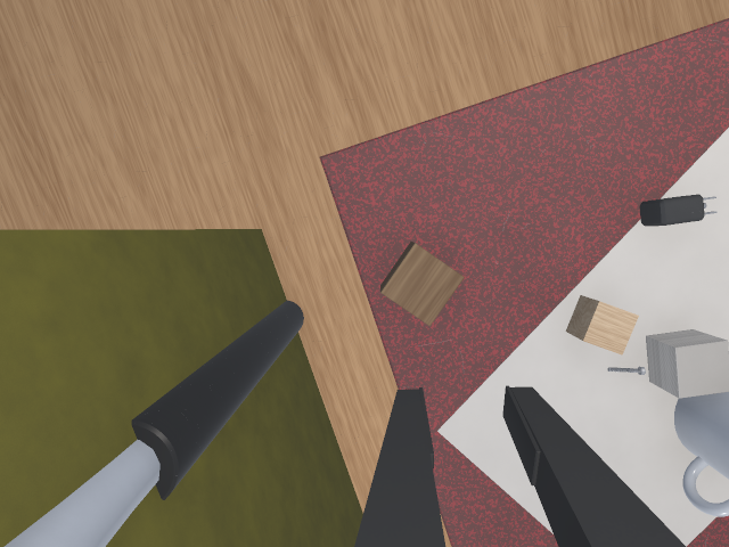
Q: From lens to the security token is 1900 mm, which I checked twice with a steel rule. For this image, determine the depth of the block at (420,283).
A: ~373 mm
